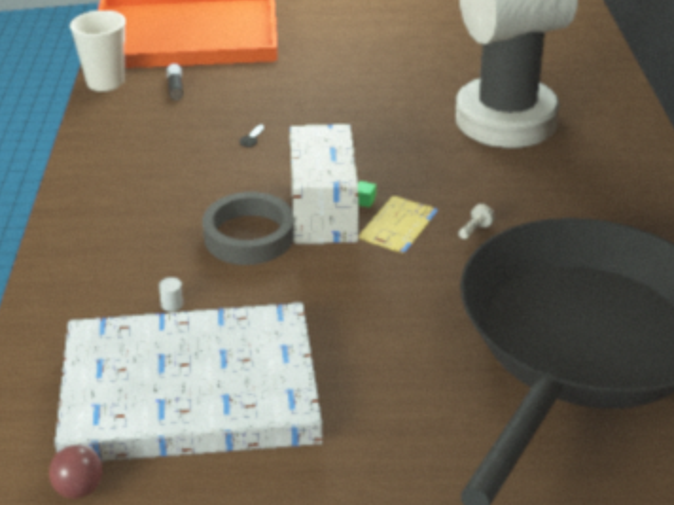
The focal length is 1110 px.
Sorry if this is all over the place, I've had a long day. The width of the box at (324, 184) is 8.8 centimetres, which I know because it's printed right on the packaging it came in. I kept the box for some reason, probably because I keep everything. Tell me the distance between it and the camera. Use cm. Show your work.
Real size = 8.8 cm (from the question)
Edge pixels: (292, 185), (356, 182)
Size in the image = sqrt((356 - 292)**2 + (185 - 182)**2) = 64 px
Distance from the camera = focal length * real size / size in the image = 1110 * 8.8 / 64 = 152.6 cm
